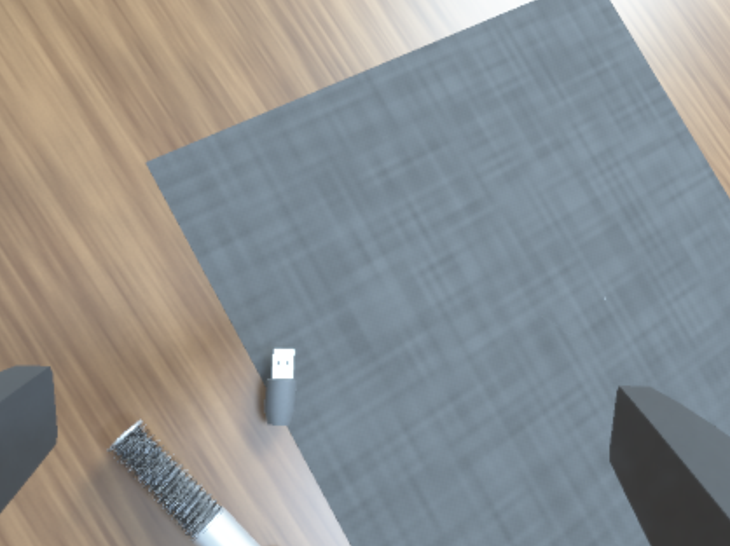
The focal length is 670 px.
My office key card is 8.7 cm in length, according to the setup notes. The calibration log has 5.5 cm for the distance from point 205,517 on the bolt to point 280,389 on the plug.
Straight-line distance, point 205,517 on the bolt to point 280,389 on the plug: 5.5 cm.
